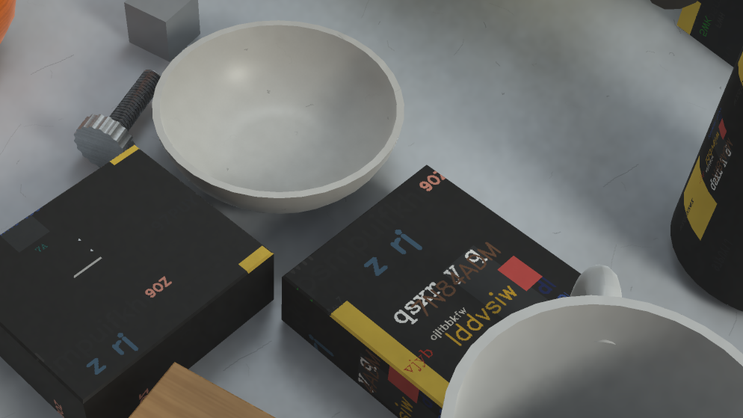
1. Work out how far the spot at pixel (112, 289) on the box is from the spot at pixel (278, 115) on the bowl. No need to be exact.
About 13 centimeters, straight-line.
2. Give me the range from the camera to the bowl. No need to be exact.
Looks like 49 centimeters.
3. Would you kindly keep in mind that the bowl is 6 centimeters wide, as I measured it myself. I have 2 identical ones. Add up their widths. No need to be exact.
It works out to 12 centimeters.
